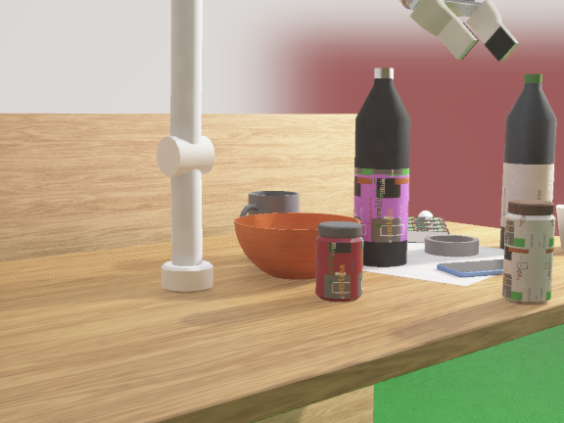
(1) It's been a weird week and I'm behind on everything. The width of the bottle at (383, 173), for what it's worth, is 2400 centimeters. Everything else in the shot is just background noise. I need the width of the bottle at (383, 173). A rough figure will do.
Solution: That 2400 centimeters doesn't fit this picture. I'd estimate 8 centimeters.
